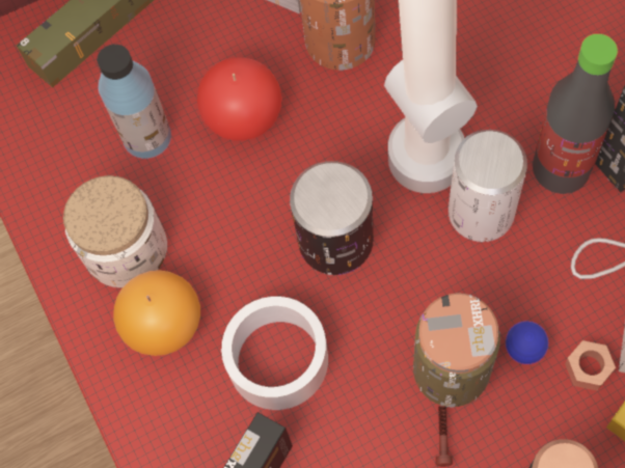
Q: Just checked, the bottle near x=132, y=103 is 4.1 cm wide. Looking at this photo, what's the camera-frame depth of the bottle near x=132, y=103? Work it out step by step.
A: True size = 4.1 cm, as given
Edges: (108, 110), (154, 91)
Size in pixels = sqrt((154 - 108)^2 + (110 - 91)^2) = 50 px
Focal length: about 1130 px
Distance = focal length * true size / size in pixels = 1130 * 4.1 / 50 = 92.7 cm
